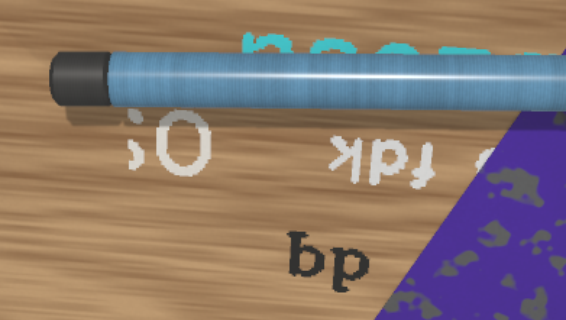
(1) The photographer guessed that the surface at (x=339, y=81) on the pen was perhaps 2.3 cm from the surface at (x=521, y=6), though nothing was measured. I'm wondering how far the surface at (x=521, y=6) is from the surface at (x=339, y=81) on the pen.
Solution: The segment joining the surface at (x=339, y=81) on the pen and the surface at (x=521, y=6) has a length of 3.5 cm.
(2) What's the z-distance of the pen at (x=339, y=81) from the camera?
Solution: Along the camera's viewing axis, the pen at (x=339, y=81) is 19.3 cm out.
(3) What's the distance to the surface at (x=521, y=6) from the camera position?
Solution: The camera is separated from the surface at (x=521, y=6) by 19.5 cm.
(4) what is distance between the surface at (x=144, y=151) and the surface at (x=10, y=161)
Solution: Between the surface at (x=144, y=151) and the surface at (x=10, y=161), the distance is 2.6 cm.
